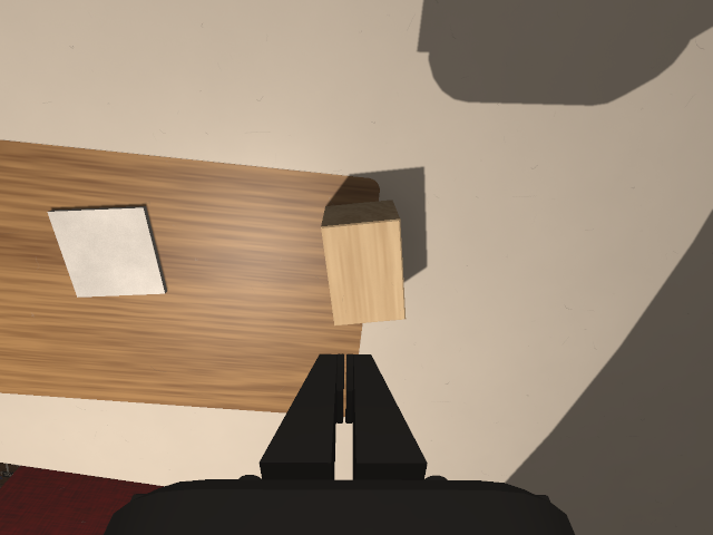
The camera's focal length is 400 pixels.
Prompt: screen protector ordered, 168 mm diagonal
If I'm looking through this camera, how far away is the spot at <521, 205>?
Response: 270 mm

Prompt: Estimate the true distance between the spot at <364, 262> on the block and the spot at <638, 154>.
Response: 191 mm

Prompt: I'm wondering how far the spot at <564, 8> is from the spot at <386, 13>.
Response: 100 mm

